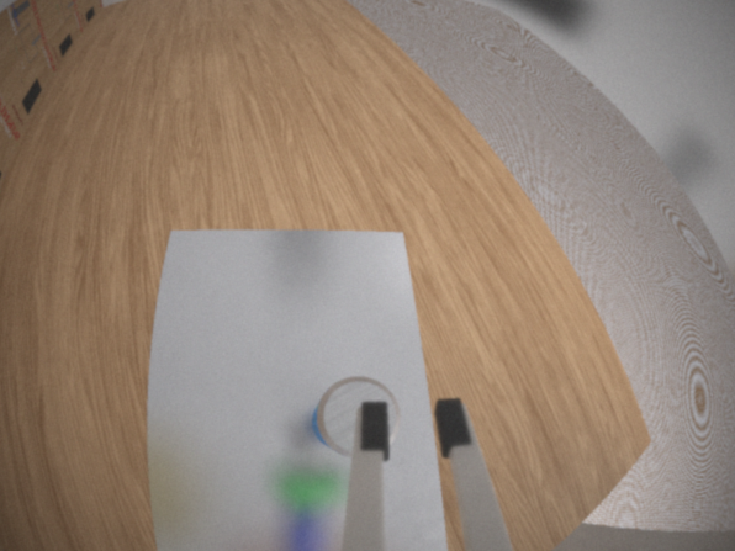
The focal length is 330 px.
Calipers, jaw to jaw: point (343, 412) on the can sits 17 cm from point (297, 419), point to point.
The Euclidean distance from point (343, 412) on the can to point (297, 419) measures 17 cm.
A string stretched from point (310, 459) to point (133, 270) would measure 36.7 cm.
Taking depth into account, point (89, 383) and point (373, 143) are 63.9 cm apart.
